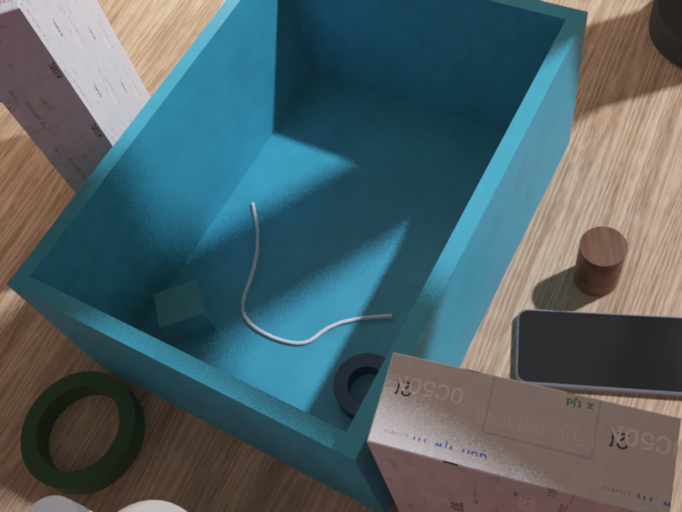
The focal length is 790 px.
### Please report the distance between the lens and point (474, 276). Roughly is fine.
The camera is 60 cm from point (474, 276).

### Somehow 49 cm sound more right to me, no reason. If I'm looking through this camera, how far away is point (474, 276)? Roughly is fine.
The camera is 60 cm from point (474, 276).

